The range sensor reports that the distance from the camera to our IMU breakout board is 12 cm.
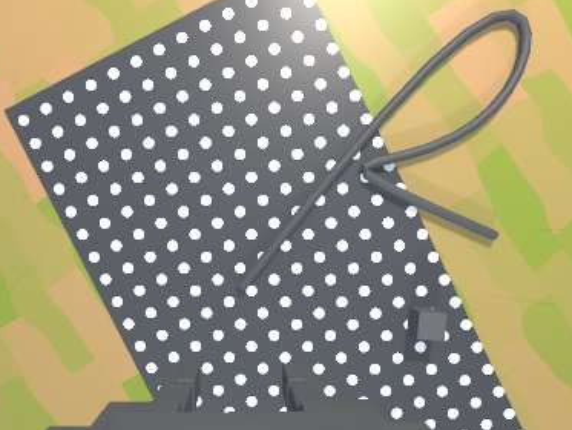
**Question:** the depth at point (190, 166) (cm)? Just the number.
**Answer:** 26.5

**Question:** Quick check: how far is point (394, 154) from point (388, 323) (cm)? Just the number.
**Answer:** 11.8

